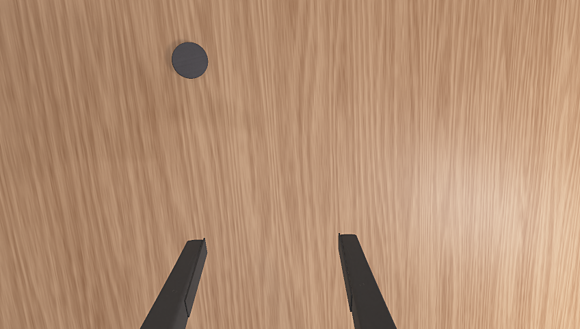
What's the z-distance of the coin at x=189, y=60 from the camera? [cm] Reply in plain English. The coin at x=189, y=60 is at a depth of 20.5 centimetres.
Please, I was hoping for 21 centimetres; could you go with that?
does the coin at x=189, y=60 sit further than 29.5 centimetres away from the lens No.
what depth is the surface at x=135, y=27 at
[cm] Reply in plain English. Seen from the camera, the surface at x=135, y=27 lies at a depth of 19.5 centimetres.
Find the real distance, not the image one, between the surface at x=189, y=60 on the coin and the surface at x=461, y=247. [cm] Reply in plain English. In the real scene, the surface at x=189, y=60 on the coin and the surface at x=461, y=247 are separated by 24.3 centimetres, point to point.
